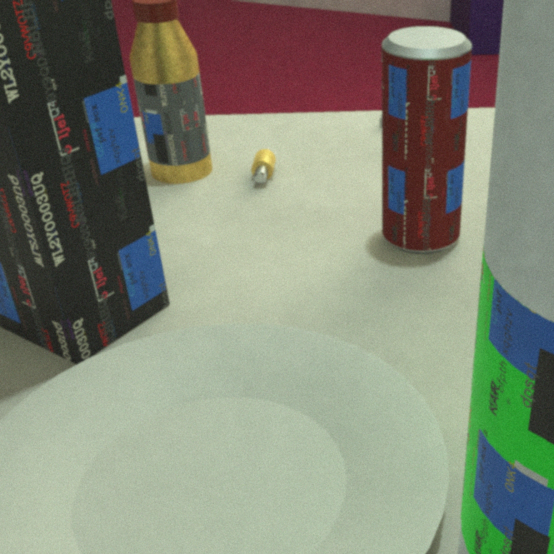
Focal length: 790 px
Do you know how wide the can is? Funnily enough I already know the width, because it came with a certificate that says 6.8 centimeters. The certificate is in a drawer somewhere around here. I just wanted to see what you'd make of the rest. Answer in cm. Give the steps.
Physical span = 6.8 cm, as given
No estimate is needed, so the answer is 6.8 cm.
